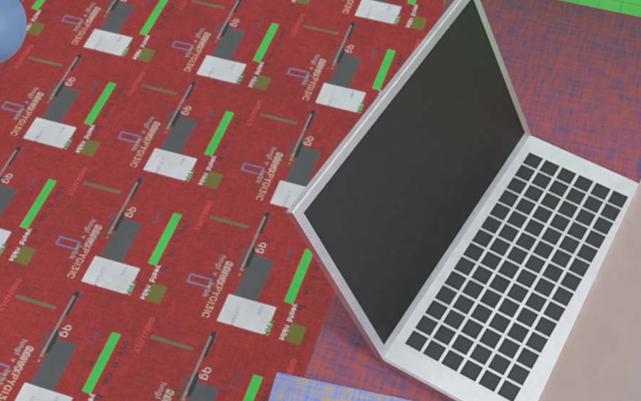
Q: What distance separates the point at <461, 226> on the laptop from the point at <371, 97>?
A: Between the point at <461, 226> on the laptop and the point at <371, 97>, the distance is 121.3 cm.
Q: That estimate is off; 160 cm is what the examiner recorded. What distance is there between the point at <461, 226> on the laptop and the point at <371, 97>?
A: Going straight from the point at <461, 226> on the laptop to the point at <371, 97> covers 160 cm.
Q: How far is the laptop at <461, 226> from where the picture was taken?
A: The distance from the camera to the laptop at <461, 226> is 123.3 cm.
